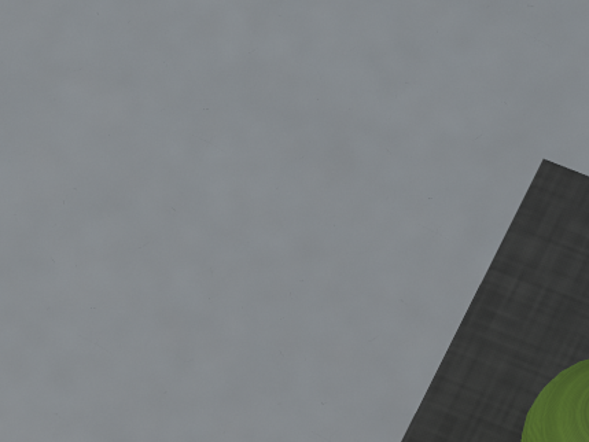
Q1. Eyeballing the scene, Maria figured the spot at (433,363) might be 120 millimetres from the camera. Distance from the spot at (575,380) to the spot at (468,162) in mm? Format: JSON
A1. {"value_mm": 907}

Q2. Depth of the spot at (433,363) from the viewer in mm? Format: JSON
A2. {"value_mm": 1785}

